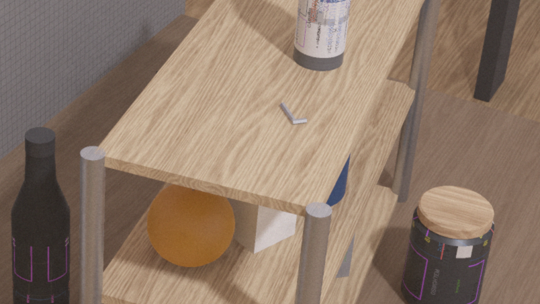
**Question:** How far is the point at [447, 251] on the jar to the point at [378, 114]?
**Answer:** About 191 millimetres, straight-line.

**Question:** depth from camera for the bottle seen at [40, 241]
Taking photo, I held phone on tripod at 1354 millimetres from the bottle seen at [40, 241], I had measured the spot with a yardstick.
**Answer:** Depth: 1354 millimetres.

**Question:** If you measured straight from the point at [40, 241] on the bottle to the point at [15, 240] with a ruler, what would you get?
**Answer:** It comes to 30 millimetres.

